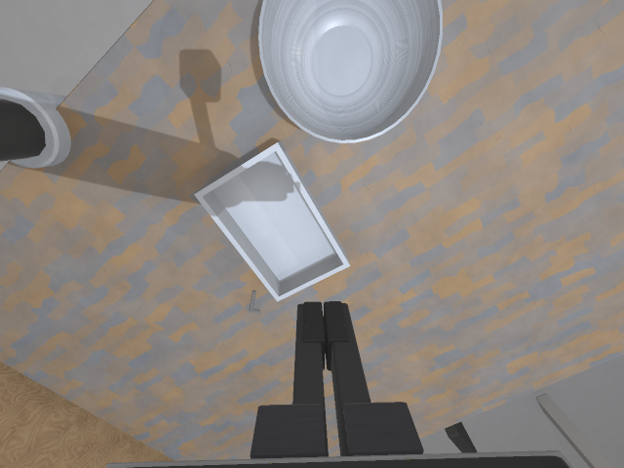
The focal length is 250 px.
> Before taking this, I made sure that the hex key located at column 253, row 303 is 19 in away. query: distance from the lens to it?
19 in
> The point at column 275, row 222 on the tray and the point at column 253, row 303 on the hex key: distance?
Roughly 6.9 in
